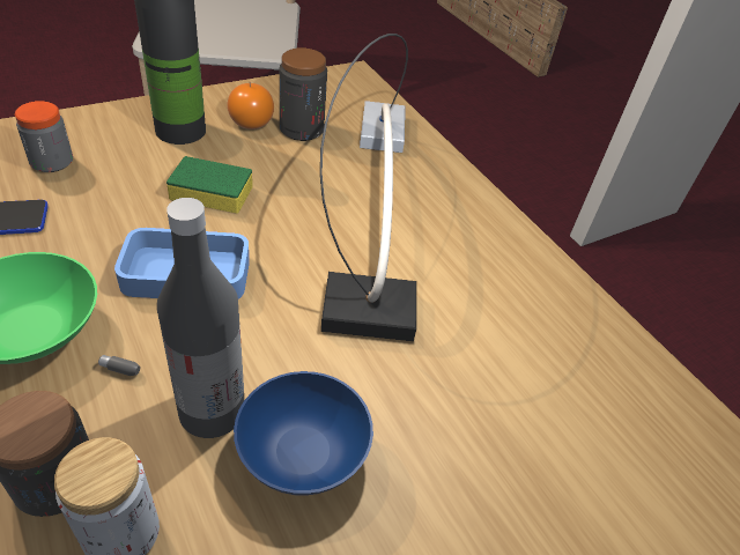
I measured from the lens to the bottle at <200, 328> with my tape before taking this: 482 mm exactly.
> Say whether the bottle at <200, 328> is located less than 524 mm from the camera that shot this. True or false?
True.
